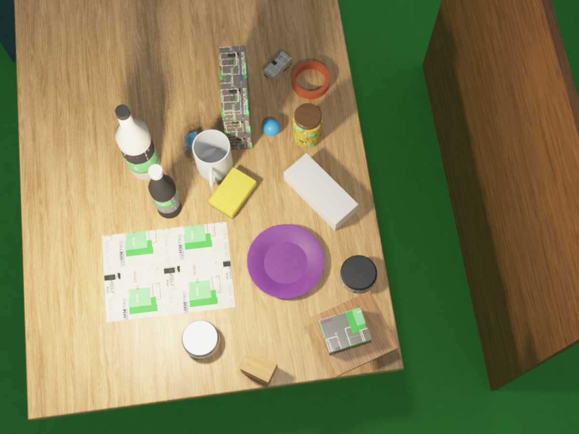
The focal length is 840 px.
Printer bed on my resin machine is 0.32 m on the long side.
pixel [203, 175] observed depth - 2.04 m
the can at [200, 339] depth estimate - 1.89 m
